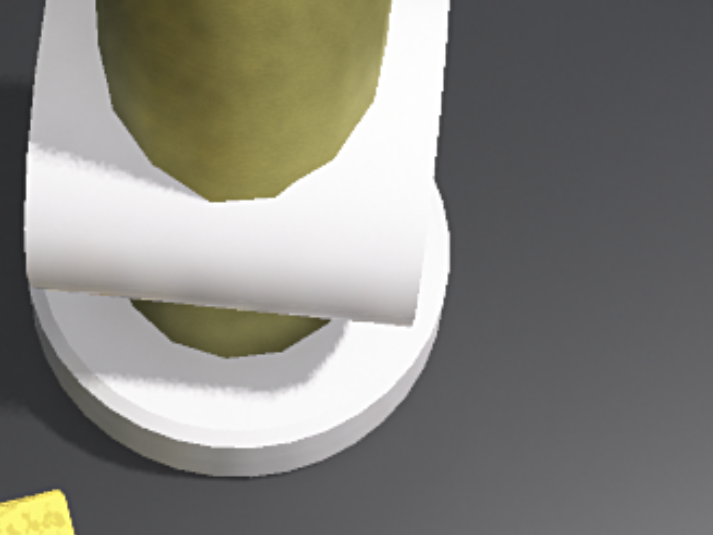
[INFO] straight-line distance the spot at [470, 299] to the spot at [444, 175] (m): 0.04
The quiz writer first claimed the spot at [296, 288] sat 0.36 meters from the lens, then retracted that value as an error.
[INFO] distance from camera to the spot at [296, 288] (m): 0.78
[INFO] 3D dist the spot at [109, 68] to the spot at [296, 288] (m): 0.08
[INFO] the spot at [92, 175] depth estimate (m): 0.76
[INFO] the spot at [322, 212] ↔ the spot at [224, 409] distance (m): 0.11
